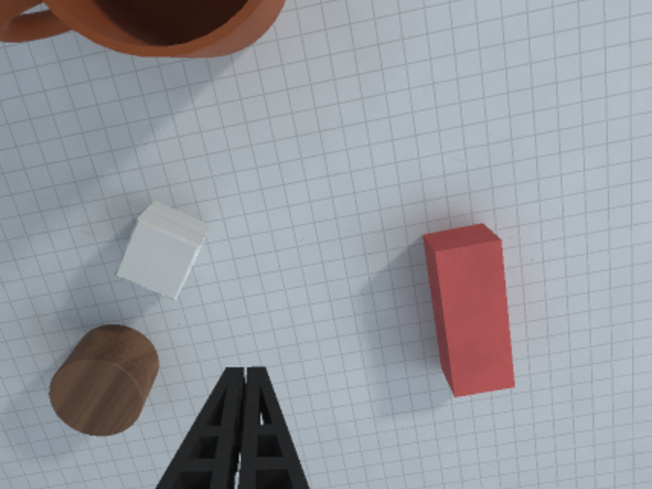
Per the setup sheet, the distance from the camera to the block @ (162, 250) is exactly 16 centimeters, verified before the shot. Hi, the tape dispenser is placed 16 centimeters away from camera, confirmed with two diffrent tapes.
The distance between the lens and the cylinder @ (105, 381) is 18 centimeters.
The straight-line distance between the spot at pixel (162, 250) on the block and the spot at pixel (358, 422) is 12 centimeters.
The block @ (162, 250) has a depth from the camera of 16 centimeters.
